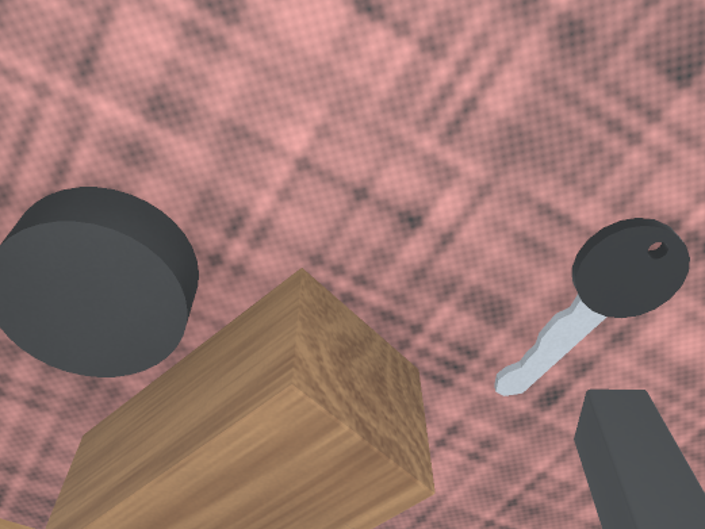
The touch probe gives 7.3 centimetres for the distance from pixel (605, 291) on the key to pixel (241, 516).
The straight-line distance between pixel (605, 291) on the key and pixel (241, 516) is 7.3 centimetres.
